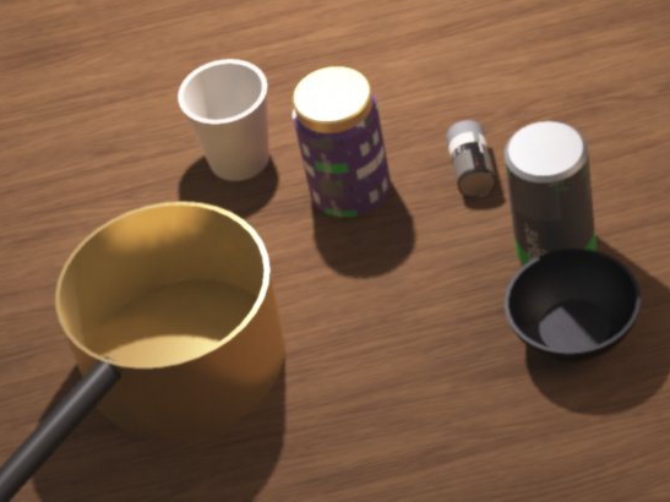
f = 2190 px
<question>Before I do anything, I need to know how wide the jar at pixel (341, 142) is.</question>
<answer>Just about 0.07 m.</answer>
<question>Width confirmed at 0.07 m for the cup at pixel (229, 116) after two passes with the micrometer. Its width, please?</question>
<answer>0.07 m, going by the figure you gave.</answer>
